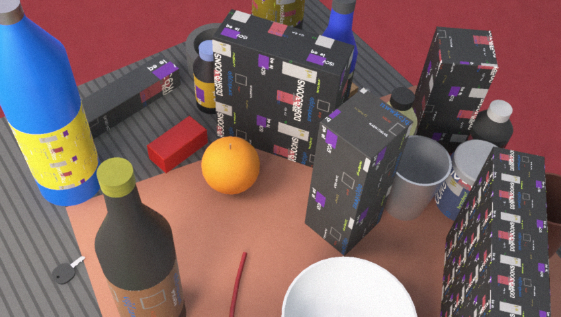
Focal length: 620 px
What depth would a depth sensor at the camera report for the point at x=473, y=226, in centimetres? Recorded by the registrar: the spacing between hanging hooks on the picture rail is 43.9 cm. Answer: 70.5 cm
